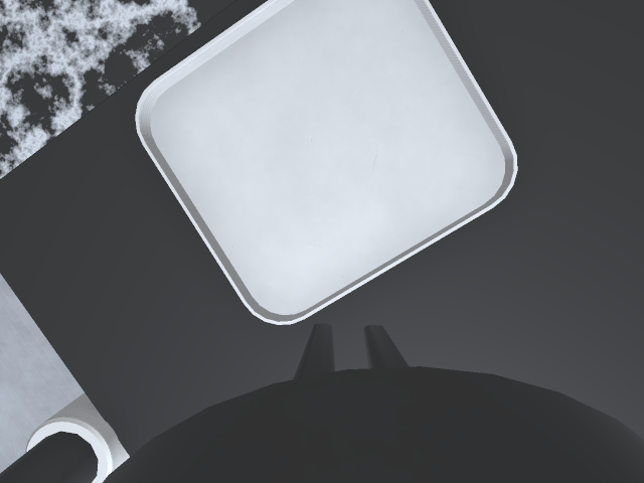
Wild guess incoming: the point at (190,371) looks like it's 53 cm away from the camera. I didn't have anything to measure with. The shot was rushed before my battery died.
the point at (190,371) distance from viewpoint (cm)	44
